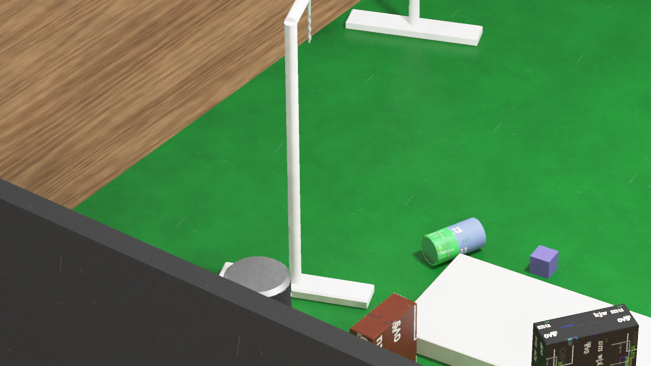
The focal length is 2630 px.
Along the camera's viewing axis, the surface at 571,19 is 10 feet out.
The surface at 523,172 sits 10 feet from the camera.
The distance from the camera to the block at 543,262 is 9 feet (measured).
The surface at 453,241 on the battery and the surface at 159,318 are 3 feet apart.
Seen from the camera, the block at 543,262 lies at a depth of 9 feet.
